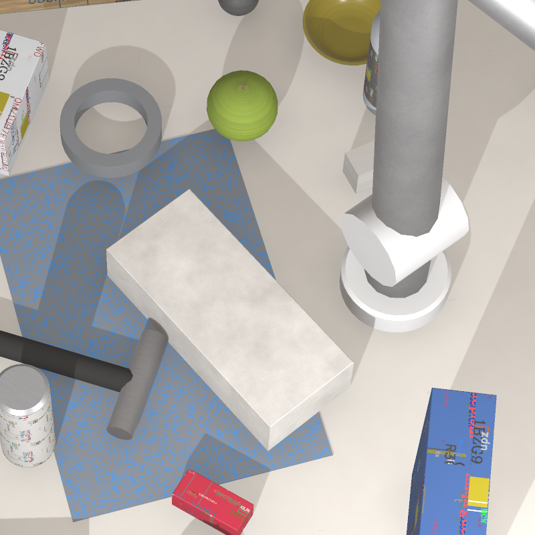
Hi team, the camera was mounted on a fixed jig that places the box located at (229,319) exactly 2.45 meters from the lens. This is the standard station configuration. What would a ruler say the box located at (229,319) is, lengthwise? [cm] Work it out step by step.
Distance from the camera ~ 245.0 cm (from the question)
Edge pixels: (142, 223), (316, 413)
Size in the image = sqrt((316 - 142)**2 + (413 - 223)**2) = 258 px
Focal length ~ 2490 px
Physical size = distance from the camera * size in the image / focal length = 245.0 * 258 / 2490 = 25.4 cm
